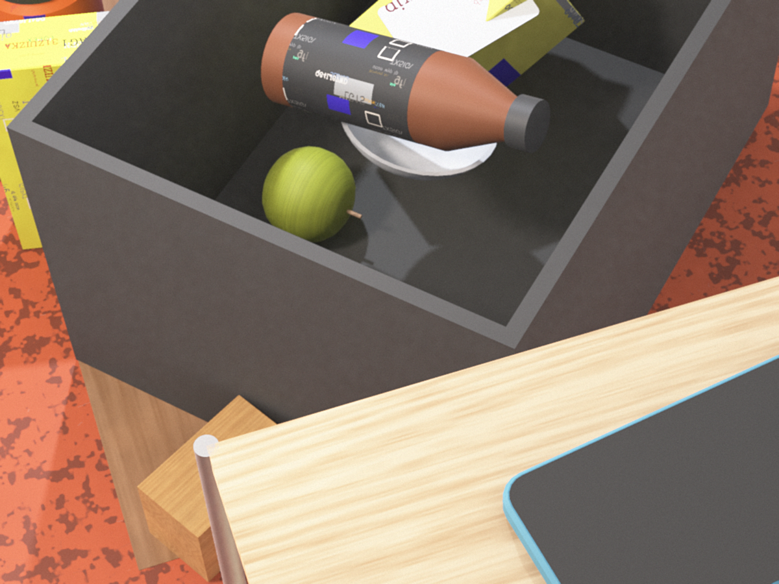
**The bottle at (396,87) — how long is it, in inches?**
7 inches

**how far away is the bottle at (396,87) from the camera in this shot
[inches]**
39 inches

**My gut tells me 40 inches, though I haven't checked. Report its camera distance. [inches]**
39 inches

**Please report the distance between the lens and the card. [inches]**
43 inches

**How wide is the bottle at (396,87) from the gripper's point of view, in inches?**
2 inches

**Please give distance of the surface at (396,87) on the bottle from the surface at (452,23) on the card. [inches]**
5 inches

